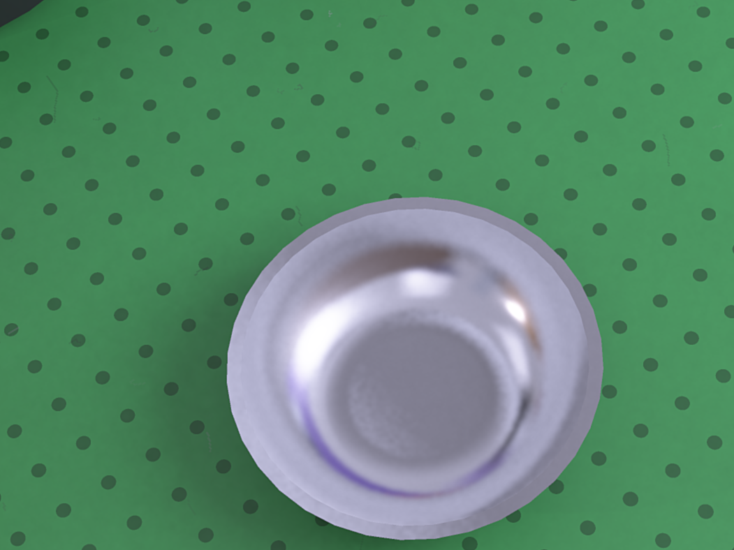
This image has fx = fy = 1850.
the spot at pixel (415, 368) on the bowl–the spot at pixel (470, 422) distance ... 0.7 in
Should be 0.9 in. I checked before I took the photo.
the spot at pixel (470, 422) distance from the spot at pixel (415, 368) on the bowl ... 0.9 in
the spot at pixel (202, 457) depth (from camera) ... 20.5 in
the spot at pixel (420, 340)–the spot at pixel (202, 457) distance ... 2.7 in
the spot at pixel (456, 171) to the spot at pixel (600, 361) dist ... 3.6 in
